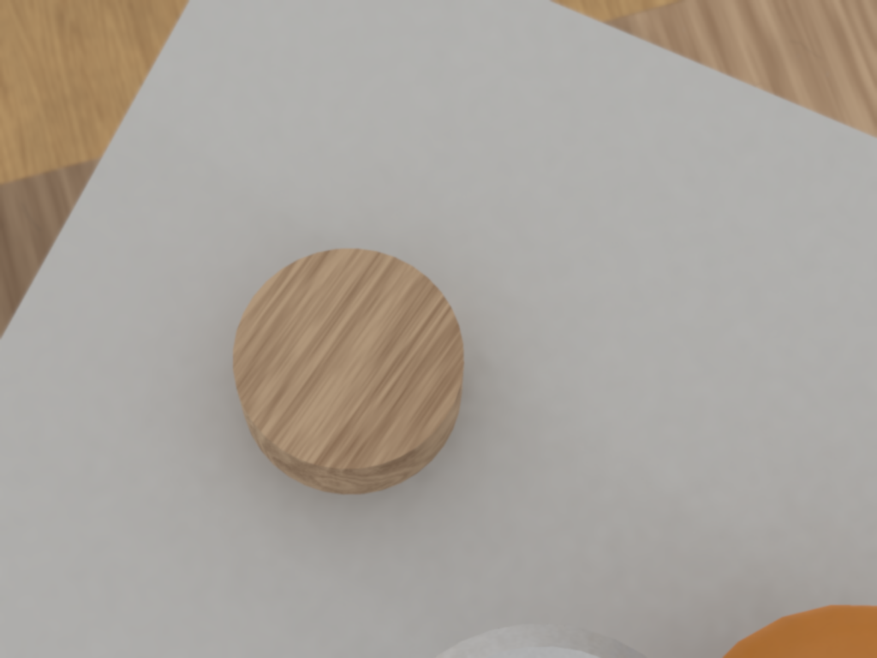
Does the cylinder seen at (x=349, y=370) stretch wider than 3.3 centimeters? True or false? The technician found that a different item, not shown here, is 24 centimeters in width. True.
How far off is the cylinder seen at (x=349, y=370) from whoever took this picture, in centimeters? 43.4 centimeters.
